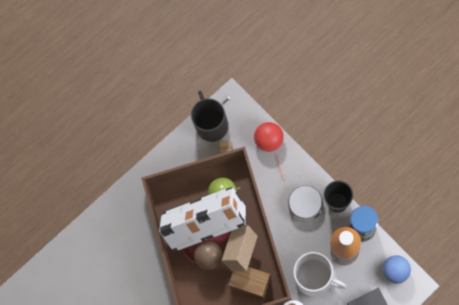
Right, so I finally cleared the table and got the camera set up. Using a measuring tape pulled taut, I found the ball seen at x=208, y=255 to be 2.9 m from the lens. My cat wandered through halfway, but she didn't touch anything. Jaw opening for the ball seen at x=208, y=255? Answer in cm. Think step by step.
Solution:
Depth = 290.0 cm (as stated)
Endpoints: (195, 255), (222, 255)
Apparent size = 222 - 195 = 27 px
Focal length ≈ 1050 px
Actual size = depth × apparent size / focal length = 290.0 × 27 / 1050 = 7.5 cm
